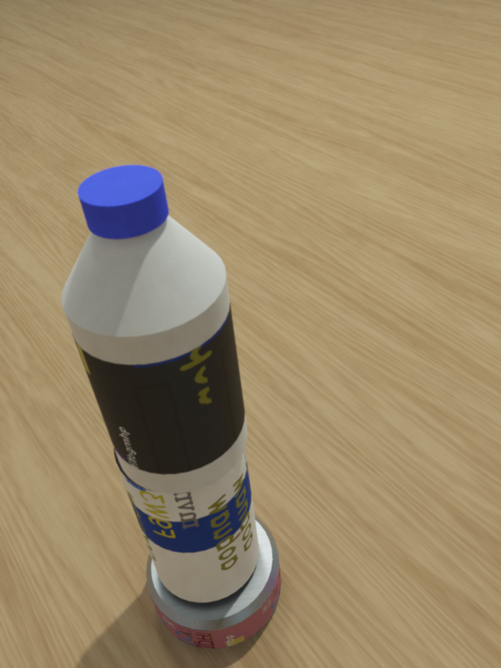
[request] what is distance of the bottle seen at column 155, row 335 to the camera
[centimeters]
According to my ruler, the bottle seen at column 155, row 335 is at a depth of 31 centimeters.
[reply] 31
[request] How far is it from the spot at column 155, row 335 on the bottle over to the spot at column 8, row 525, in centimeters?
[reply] 44
